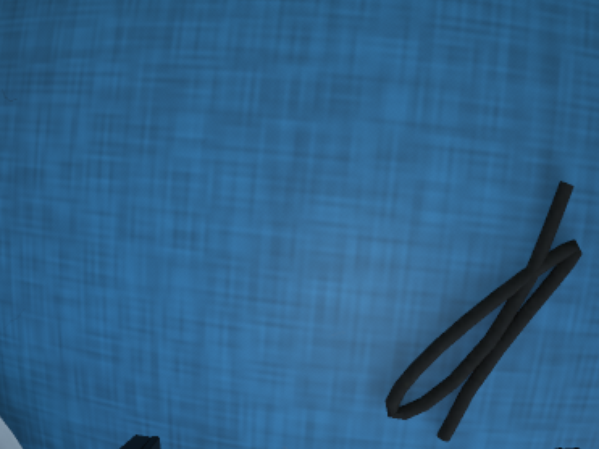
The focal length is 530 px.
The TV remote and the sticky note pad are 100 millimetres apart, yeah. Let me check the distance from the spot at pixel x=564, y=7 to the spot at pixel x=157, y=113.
The distance is about 148 millimetres.
